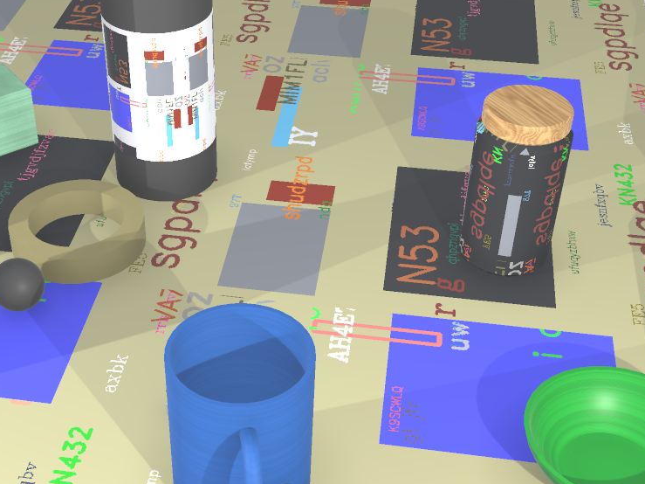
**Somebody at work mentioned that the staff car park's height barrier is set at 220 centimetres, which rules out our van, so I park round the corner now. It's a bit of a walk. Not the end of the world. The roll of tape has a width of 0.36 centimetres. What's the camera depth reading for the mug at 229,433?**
It's roughly 60.7 centimetres from the lens.

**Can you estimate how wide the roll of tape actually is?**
That 0.36 centimetres doesn't fit this picture. I'd estimate 10.5 centimetres.

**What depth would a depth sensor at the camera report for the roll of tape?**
Estimated at 83.3 centimetres.

